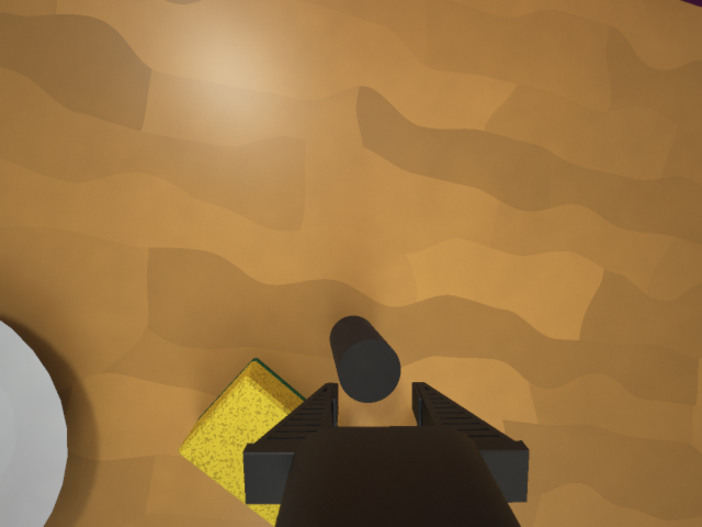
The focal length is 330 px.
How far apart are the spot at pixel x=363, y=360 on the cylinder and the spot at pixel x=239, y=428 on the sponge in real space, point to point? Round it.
Measured in 3D, the distance from the spot at pixel x=363, y=360 on the cylinder to the spot at pixel x=239, y=428 on the sponge is 9 centimeters.
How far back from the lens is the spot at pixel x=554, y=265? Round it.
The z-distance from the camera to the spot at pixel x=554, y=265 is 25 centimeters.
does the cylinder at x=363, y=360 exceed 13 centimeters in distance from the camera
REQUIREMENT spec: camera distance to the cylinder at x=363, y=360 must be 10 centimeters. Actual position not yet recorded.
yes
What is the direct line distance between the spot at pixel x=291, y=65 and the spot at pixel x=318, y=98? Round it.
Taking depth into account, the spot at pixel x=291, y=65 and the spot at pixel x=318, y=98 are 3 centimeters apart.
